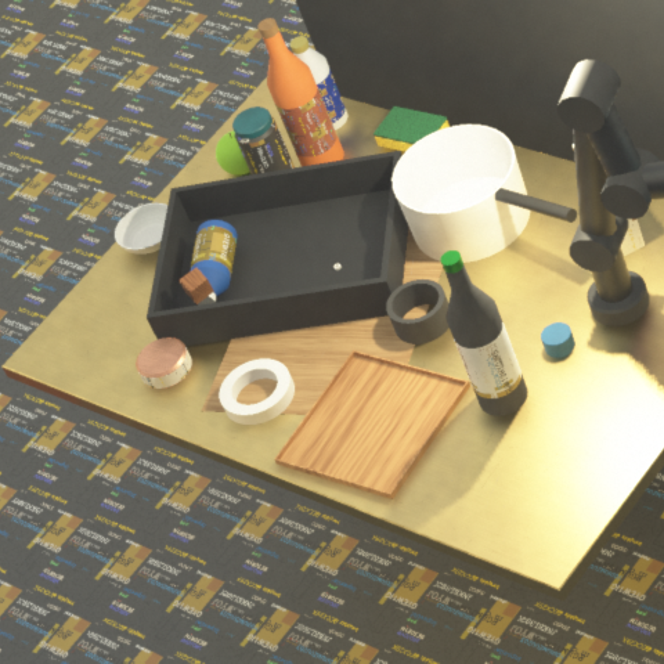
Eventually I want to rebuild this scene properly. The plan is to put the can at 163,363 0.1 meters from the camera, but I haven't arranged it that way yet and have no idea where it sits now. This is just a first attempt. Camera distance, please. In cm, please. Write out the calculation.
Actual size ~ 8.3 cm
Edges: (140, 375), (187, 351)
Size in the image = sqrt((187 - 140)**2 + (375 - 351)**2) = 53 px
Focal length ~ 2610 px
Depth = focal length * actual size / size in the image = 2610 * 8.3 / 53 = 408.7 cm
